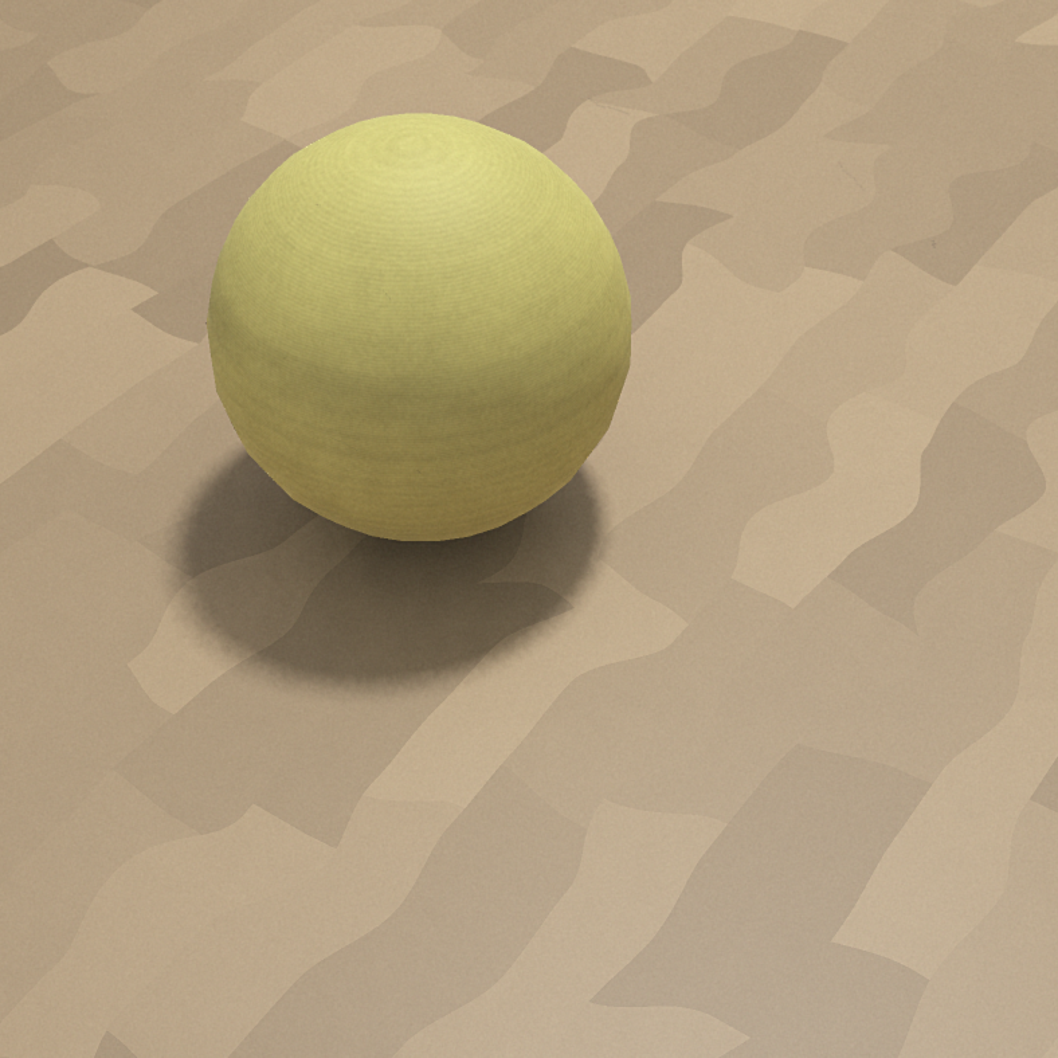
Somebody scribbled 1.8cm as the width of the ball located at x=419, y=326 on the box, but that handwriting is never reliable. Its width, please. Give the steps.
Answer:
Distance from the camera ≈ 25.0 cm
Opposite edges: (207, 327), (630, 327)
Apparent size = 630 - 207 = 423 px
Focal length ≈ 1950 px
Actual size = distance from the camera * apparent size / focal length = 25.0 * 423 / 1950 = 5.4 cm
